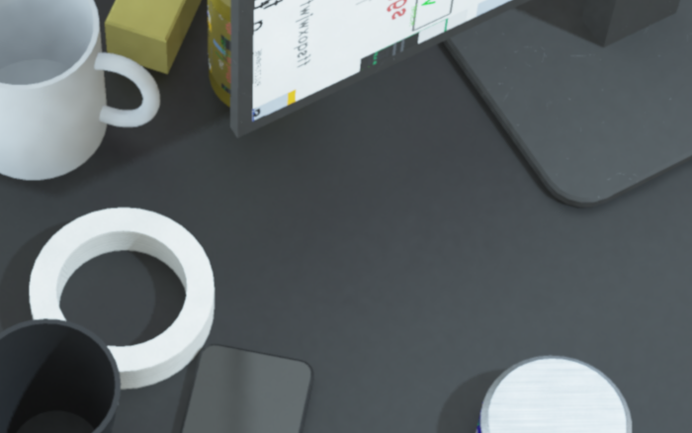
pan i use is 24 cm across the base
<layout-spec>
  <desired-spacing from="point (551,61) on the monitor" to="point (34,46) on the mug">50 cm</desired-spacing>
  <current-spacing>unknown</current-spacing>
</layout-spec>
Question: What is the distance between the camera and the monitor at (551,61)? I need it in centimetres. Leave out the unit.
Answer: 139.7

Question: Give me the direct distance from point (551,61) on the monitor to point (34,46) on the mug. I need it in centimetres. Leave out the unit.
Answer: 32

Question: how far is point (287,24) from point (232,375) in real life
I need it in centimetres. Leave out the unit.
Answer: 23.4

